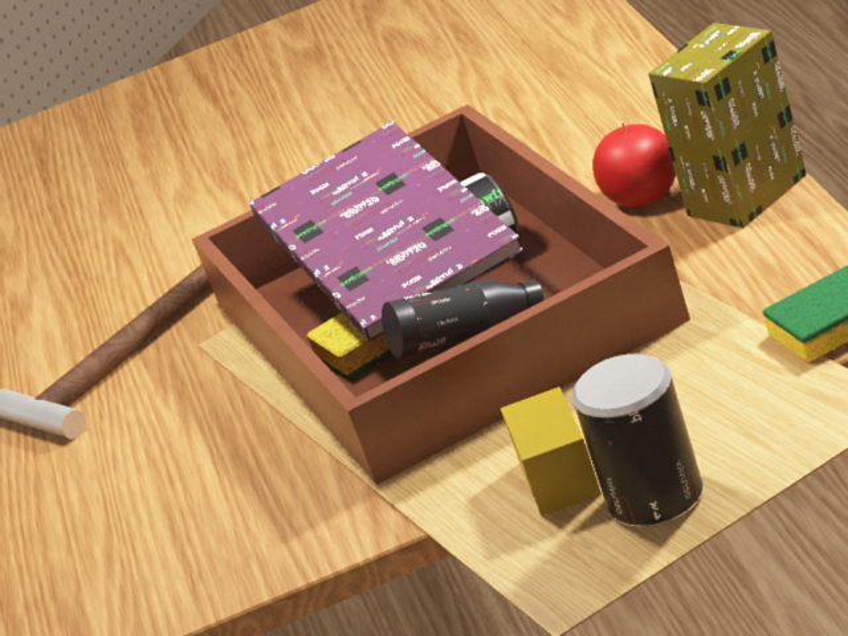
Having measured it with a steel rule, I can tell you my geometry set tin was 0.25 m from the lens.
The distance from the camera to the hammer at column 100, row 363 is 2.06 m.
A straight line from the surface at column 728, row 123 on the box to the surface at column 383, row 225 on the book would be 0.31 m long.
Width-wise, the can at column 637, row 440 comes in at 0.07 m.
